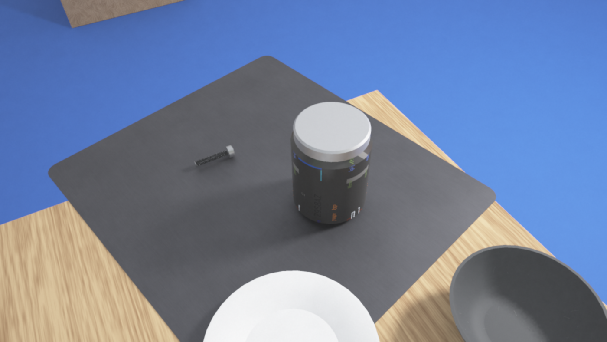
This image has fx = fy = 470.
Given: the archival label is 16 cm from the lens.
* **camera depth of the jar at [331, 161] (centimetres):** 45.4
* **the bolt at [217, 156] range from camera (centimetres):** 59.3
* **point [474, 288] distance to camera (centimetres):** 45.6
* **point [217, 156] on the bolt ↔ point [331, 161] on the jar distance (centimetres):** 19.5
